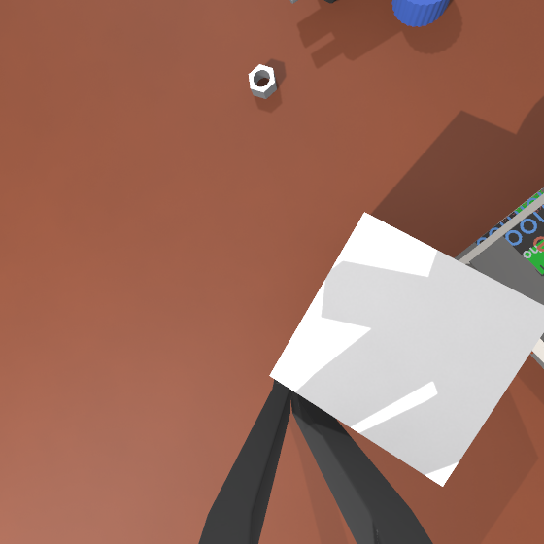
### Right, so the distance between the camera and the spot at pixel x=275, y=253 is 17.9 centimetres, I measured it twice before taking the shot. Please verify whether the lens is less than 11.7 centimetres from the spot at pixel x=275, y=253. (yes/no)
no

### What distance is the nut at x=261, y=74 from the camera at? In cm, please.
17.7 centimetres

